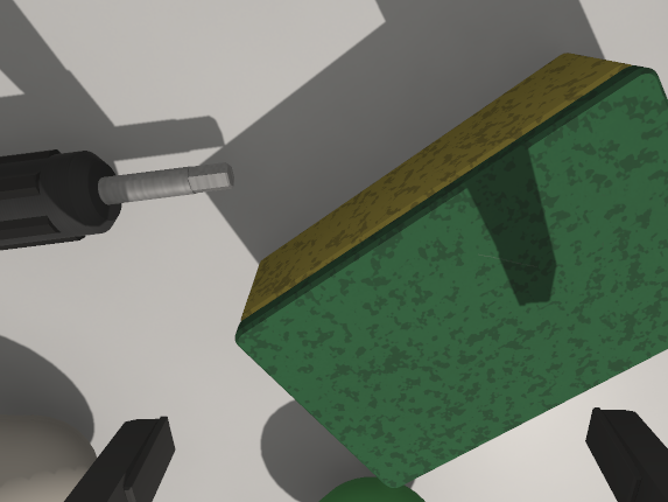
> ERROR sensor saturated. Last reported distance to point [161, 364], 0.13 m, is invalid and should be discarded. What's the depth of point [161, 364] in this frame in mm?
Point [161, 364] sits 172 mm from the camera.
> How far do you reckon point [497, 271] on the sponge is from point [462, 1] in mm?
From point [497, 271] on the sponge to point [462, 1] it is 69 mm.
